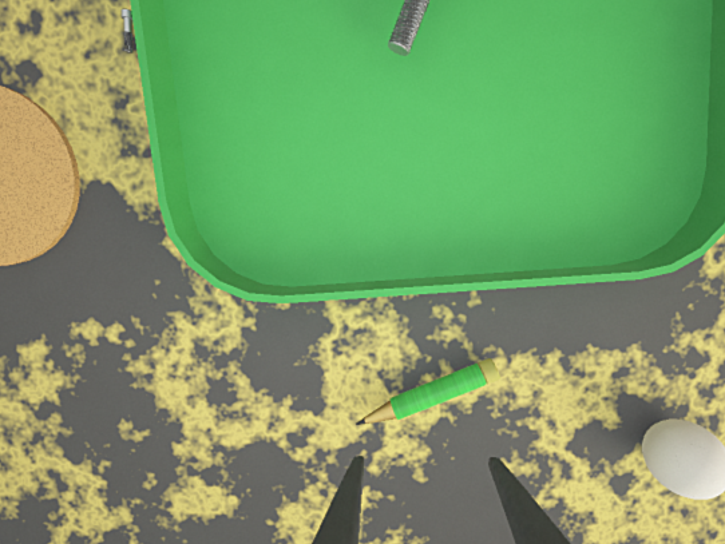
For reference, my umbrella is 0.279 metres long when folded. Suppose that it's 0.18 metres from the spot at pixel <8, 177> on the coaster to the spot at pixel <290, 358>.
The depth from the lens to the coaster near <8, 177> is 0.213 metres.
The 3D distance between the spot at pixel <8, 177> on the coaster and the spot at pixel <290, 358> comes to 0.18 metres.
